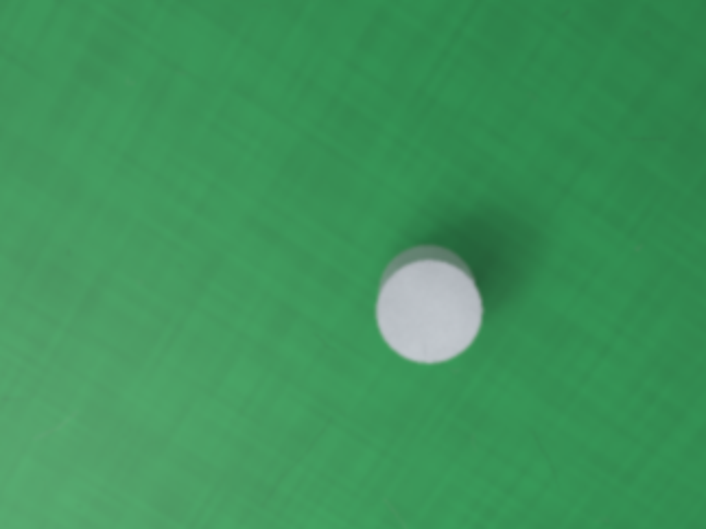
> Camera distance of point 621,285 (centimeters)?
26.4 centimetres
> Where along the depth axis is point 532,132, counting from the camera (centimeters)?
25.8 centimetres
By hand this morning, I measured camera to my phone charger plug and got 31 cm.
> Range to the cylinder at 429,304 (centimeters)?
24.4 centimetres
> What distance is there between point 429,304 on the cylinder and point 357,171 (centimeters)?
4.3 centimetres
